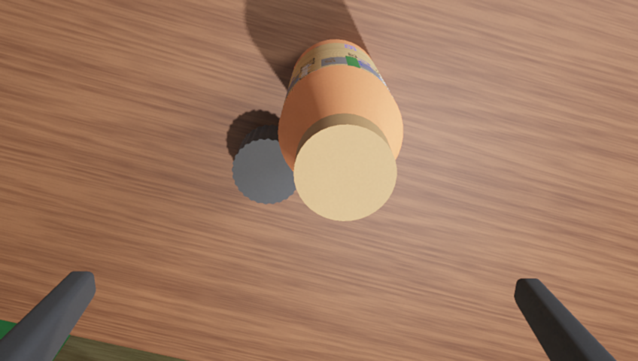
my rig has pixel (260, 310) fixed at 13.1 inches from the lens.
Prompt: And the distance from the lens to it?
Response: 13.1 inches

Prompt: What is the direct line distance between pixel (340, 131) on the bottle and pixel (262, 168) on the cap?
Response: approximately 4.9 inches

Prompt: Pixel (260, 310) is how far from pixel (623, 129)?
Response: approximately 9.1 inches

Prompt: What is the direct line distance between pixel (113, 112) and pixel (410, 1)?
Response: approximately 6.5 inches

